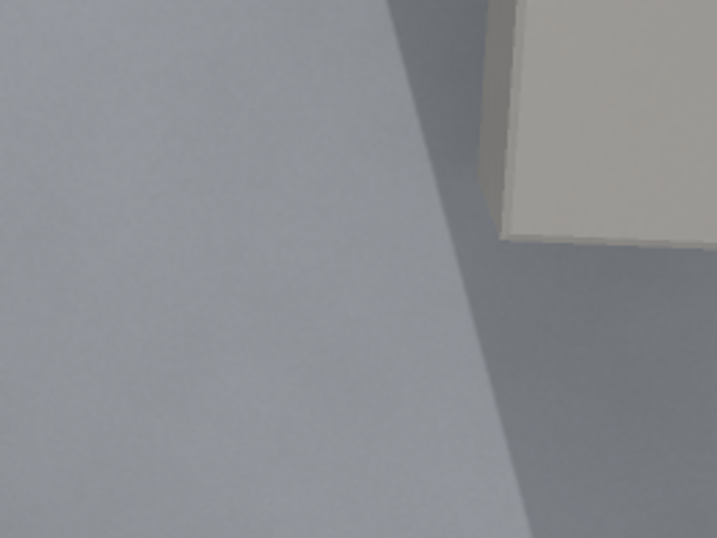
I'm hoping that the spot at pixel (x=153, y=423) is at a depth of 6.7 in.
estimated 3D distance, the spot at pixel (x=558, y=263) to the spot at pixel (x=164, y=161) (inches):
1.6
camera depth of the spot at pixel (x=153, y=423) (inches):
5.5
